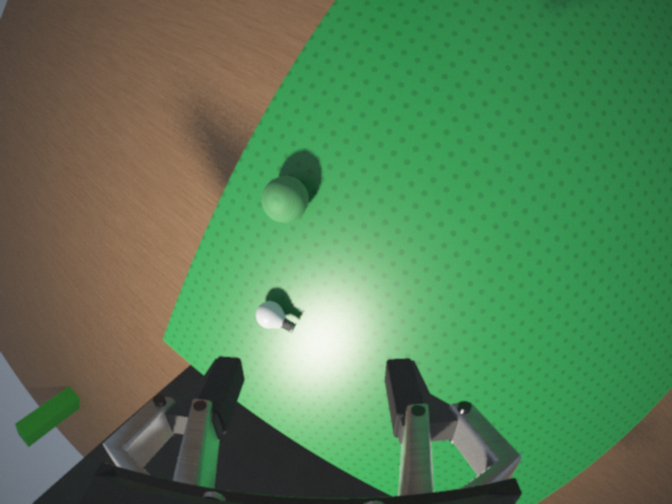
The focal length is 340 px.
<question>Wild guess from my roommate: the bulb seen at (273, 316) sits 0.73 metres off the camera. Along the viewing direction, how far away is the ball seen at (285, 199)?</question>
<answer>0.375 metres or so.</answer>
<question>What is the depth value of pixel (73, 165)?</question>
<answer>Roughly 1.718 metres from the viewpoint.</answer>
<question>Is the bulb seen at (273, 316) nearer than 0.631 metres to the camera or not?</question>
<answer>yes</answer>
